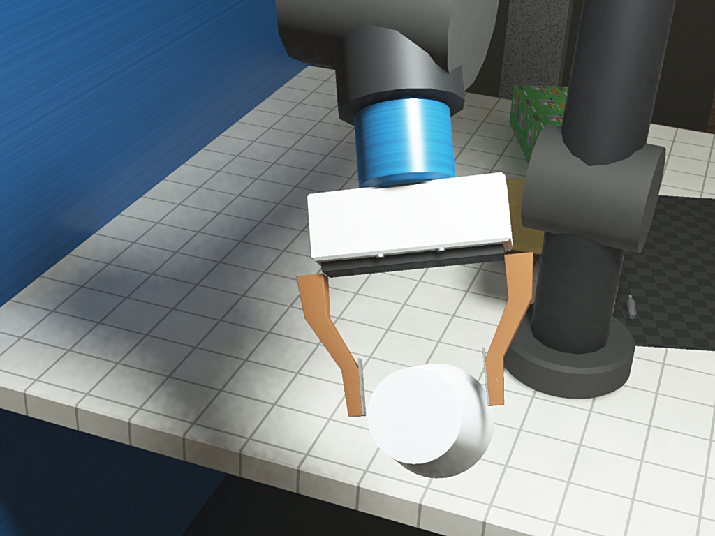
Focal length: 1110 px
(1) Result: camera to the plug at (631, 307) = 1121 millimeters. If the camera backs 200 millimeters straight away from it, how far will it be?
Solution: That comes to 1321 millimeters.
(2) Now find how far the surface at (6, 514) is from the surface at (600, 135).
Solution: It comes to 730 millimeters.
